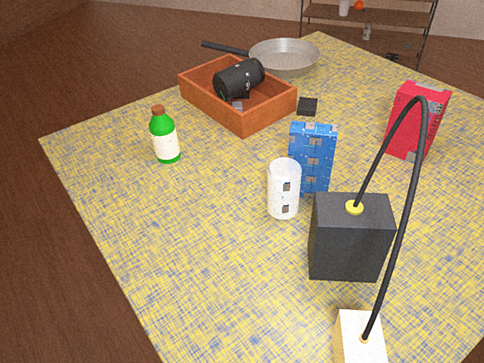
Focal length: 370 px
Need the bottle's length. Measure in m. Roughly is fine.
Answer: 0.15
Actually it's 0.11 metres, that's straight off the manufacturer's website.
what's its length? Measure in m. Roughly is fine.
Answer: 0.11
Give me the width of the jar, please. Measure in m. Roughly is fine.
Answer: 0.06
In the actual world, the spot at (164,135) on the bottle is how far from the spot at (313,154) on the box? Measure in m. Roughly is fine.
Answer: 0.26
